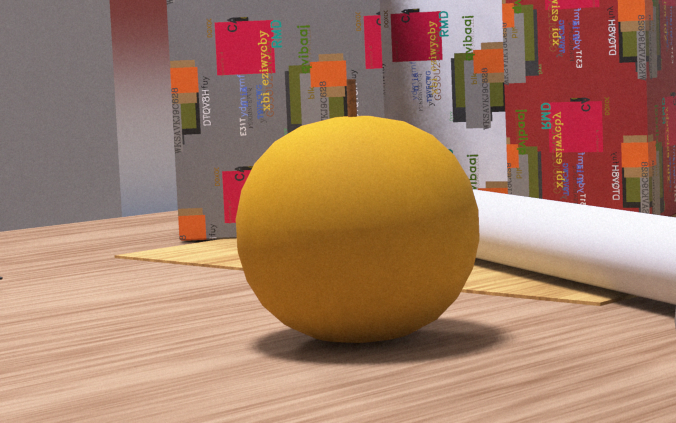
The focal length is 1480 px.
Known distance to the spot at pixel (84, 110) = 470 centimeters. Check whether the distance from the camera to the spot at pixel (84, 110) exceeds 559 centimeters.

No.

